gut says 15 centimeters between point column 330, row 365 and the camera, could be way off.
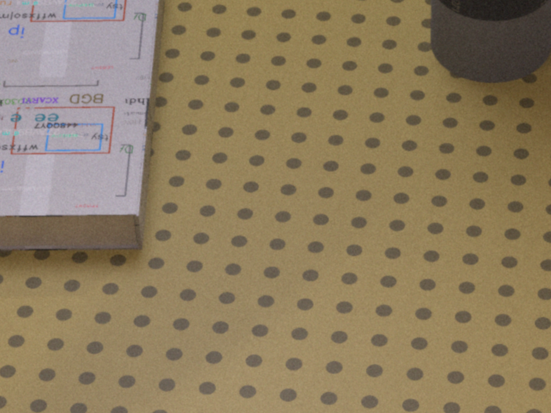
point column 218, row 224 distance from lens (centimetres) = 112
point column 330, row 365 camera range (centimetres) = 106
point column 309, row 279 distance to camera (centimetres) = 110
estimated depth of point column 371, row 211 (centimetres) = 112
